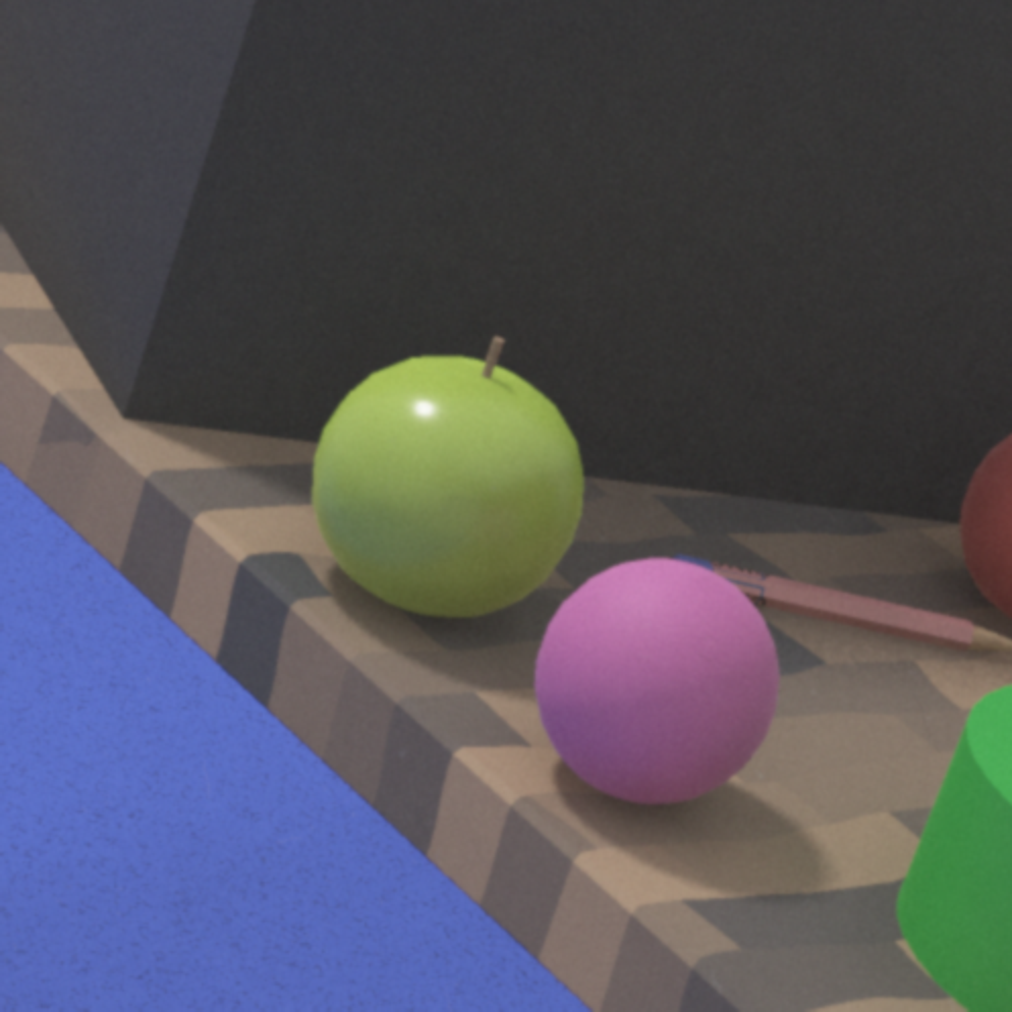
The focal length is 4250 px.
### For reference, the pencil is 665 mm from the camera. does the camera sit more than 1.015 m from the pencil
No.

